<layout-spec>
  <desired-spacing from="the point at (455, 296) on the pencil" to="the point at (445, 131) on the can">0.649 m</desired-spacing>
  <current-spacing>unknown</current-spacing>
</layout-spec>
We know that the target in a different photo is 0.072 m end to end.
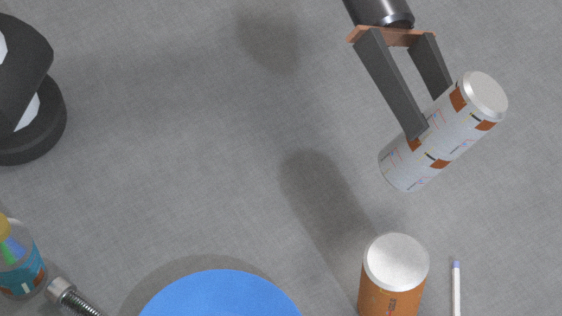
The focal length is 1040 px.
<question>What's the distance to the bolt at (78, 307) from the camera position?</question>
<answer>Maybe 1.106 m.</answer>
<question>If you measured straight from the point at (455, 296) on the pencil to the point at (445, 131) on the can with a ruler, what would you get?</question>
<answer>Close to 0.263 m.</answer>
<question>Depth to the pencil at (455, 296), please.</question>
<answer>Depth: 1.124 m.</answer>
